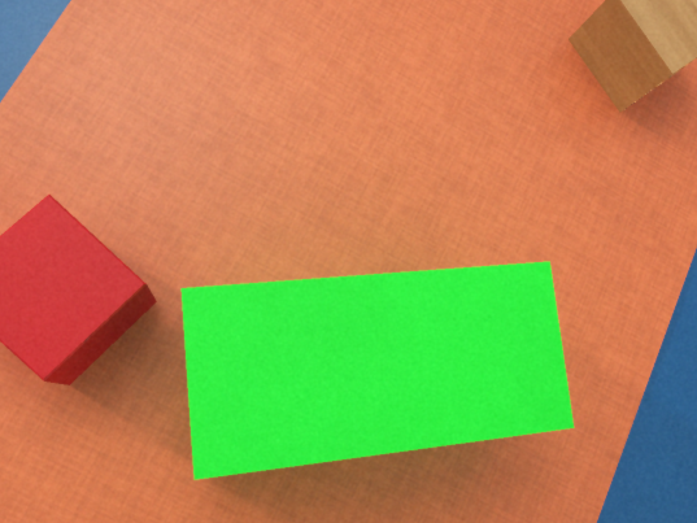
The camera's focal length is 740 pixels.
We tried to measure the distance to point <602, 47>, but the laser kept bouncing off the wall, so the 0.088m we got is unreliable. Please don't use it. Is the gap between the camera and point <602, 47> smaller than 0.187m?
no

